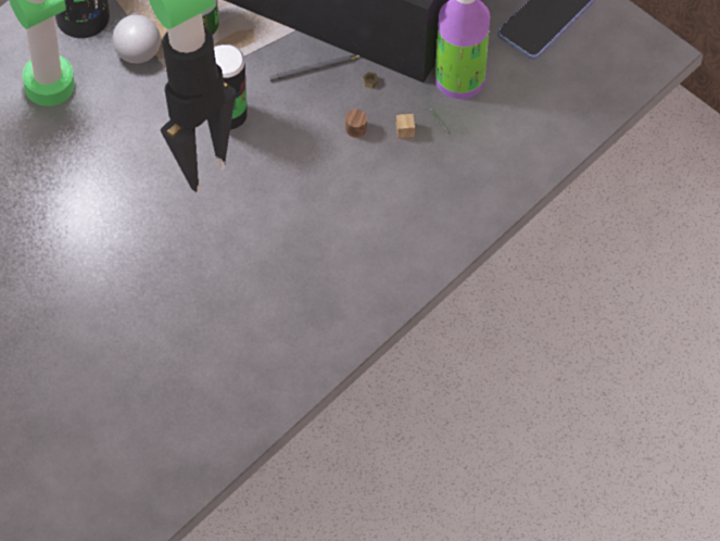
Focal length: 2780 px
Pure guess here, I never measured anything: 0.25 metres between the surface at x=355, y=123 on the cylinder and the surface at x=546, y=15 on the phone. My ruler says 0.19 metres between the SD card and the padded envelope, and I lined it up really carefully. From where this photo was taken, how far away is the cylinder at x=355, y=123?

It's 3.77 metres away.

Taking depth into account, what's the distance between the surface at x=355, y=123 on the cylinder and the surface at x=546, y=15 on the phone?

About 0.33 metres apart.

